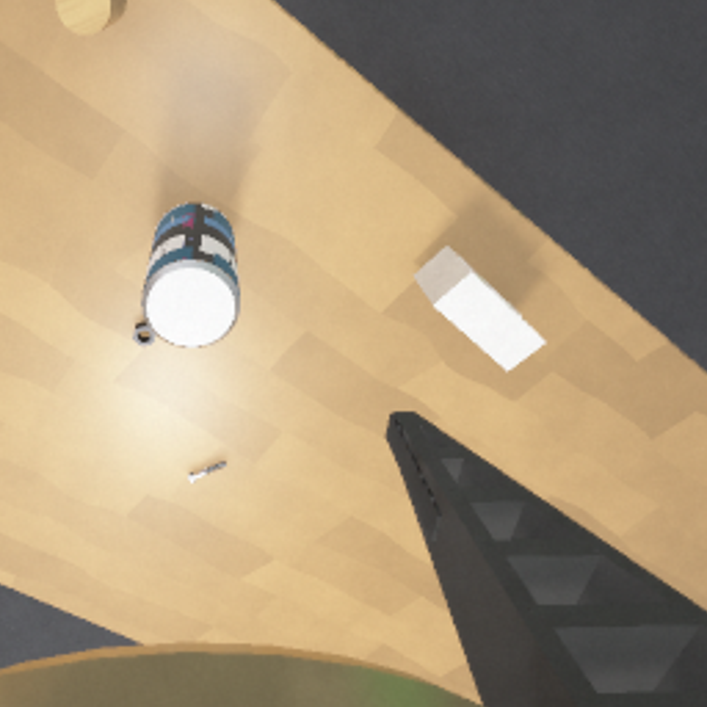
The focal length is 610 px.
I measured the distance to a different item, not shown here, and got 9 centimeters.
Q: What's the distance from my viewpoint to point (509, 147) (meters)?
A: roughly 1.171 m
